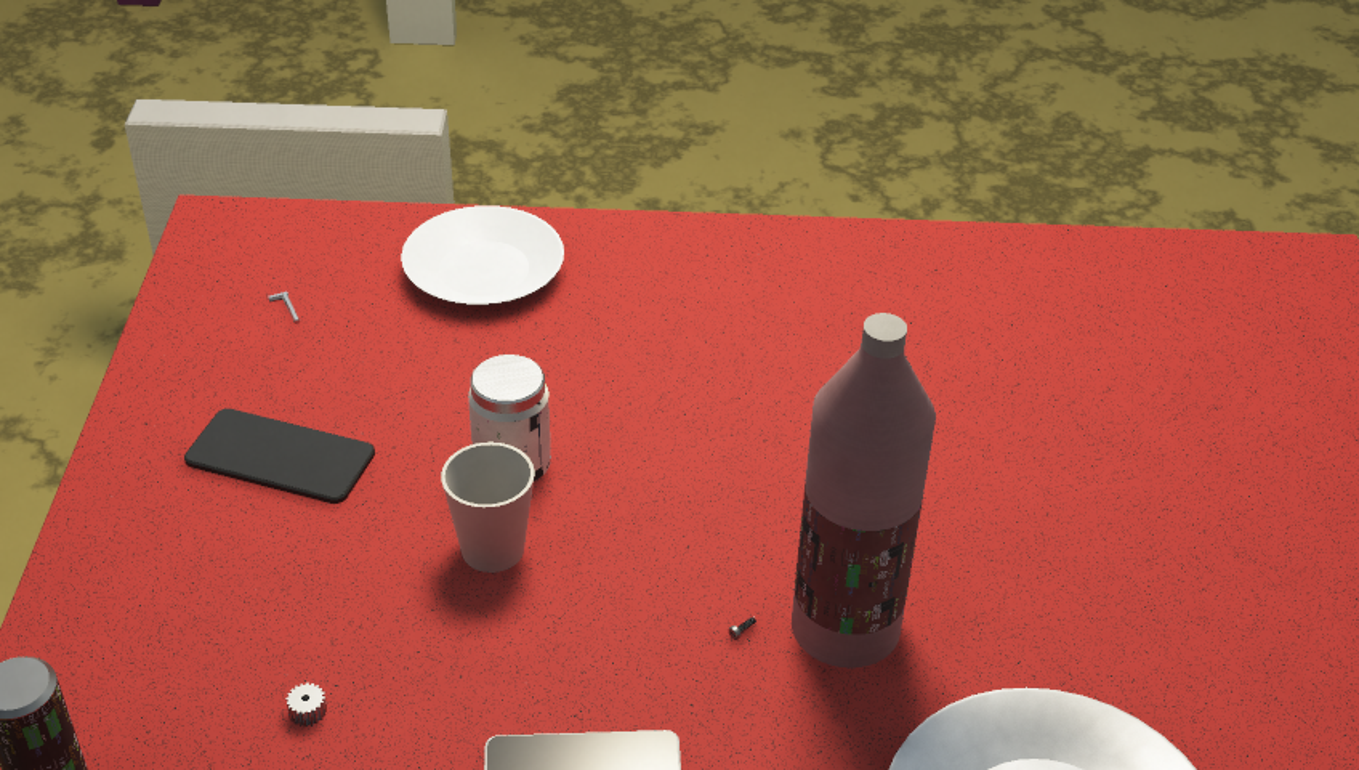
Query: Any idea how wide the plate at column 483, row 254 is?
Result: 16 centimeters
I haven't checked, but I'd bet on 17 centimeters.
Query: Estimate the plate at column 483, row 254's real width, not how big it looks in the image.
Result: 16 centimeters
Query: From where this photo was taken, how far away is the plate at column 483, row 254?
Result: 175 centimeters
